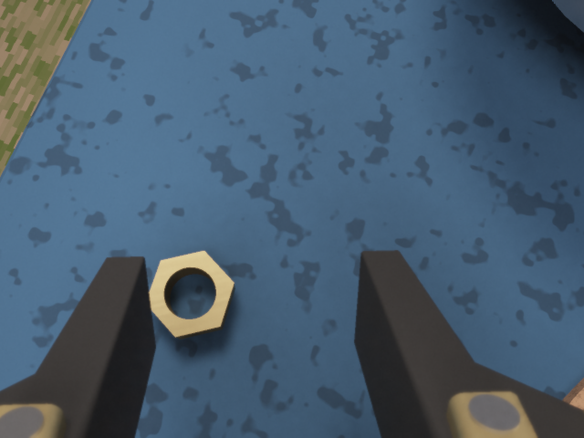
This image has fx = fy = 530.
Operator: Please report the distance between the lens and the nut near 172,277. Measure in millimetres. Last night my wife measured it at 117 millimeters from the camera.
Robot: The camera is 117 millimeters from the nut near 172,277.
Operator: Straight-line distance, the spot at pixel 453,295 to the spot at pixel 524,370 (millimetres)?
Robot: It comes to 22 millimeters.
